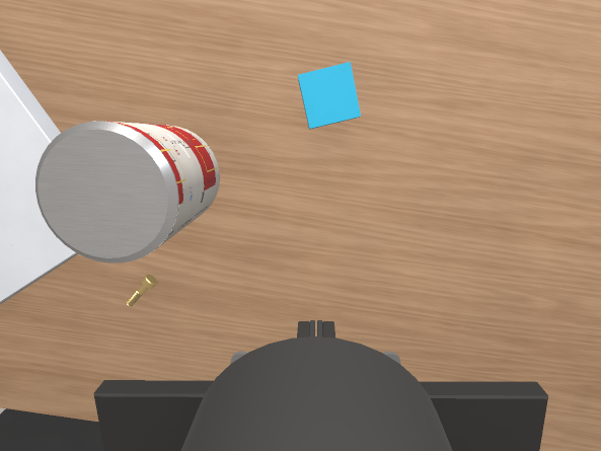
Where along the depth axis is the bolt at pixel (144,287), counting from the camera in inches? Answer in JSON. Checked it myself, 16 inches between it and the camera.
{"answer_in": 16}

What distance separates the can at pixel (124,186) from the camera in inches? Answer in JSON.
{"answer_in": 10}

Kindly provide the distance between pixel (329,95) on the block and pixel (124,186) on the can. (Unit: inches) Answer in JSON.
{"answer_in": 7}

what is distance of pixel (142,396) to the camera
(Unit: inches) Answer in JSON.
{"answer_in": 4.8}

